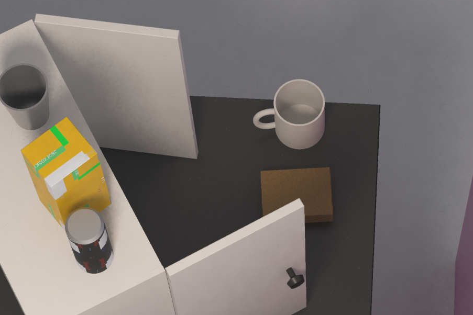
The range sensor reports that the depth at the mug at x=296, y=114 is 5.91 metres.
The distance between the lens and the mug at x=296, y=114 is 5.91 metres.
